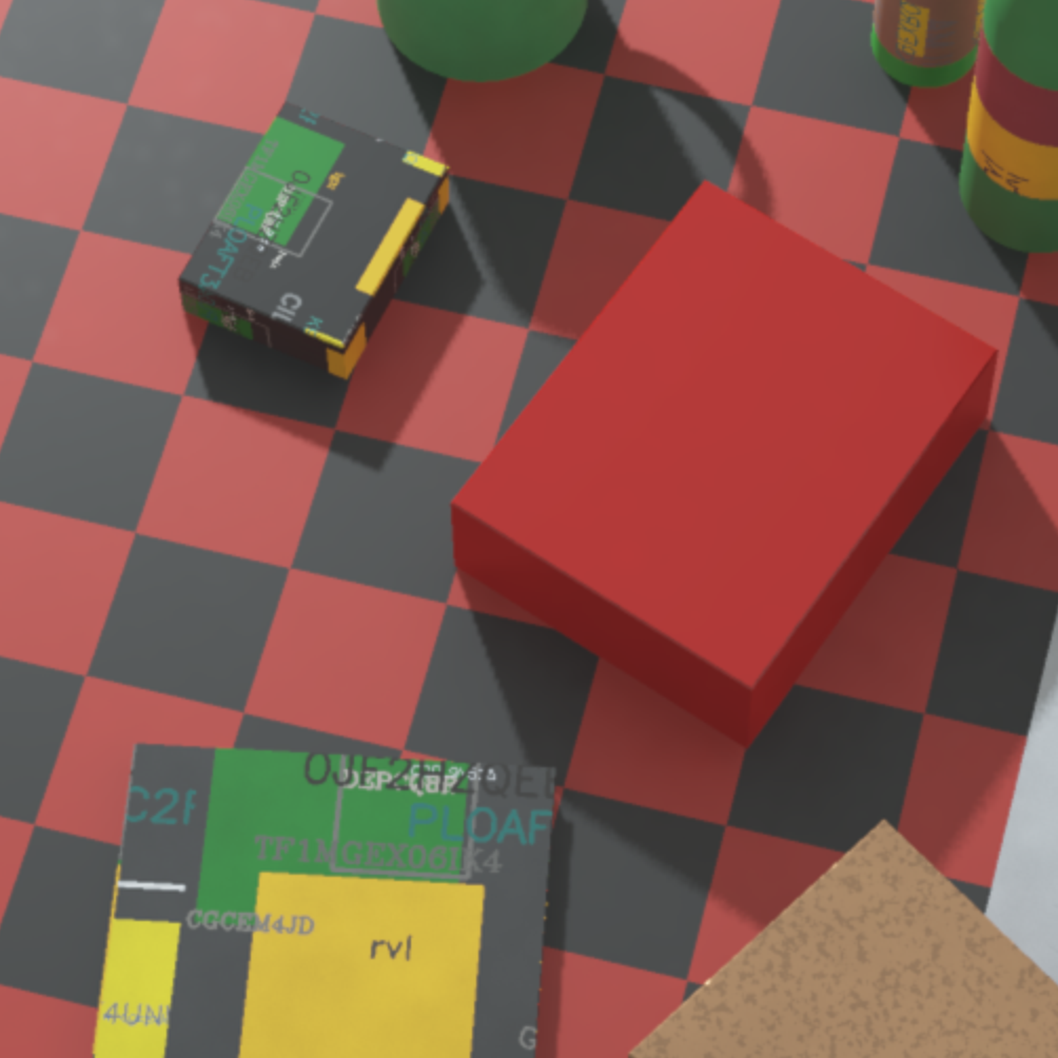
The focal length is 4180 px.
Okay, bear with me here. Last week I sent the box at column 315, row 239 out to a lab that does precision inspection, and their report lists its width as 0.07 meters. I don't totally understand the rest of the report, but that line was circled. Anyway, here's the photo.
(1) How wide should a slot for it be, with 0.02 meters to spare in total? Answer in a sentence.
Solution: Going by the figure you gave, it's 0.09 meters.
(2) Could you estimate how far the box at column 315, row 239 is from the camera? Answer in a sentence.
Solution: The box at column 315, row 239 has a depth from the camera of 1.48 meters.
